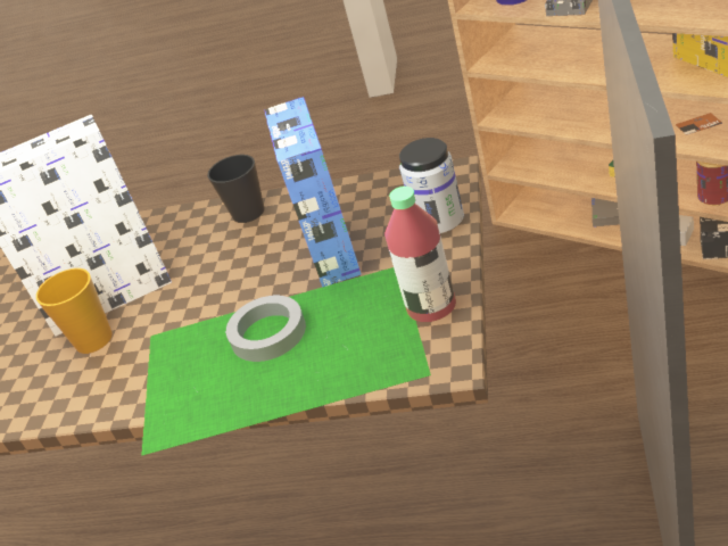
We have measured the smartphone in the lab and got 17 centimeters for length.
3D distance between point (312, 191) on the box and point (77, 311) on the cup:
37.4 centimeters
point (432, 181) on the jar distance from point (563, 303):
98.4 centimeters
